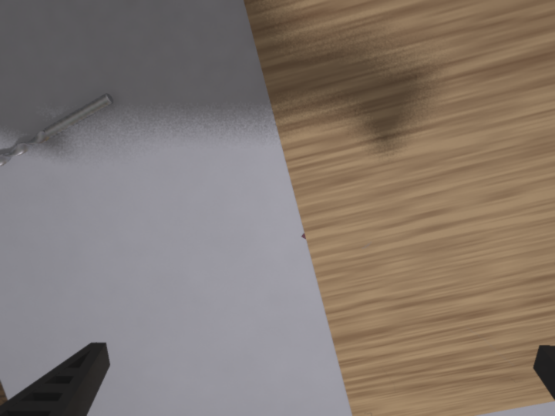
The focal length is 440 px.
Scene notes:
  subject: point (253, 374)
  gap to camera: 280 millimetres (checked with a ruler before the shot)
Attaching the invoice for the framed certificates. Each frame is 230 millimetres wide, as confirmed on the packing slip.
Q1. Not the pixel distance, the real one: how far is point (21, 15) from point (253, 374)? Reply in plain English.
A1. It comes to 229 millimetres.

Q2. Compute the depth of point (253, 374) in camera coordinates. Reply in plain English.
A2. The stated value is 280 millimetres.

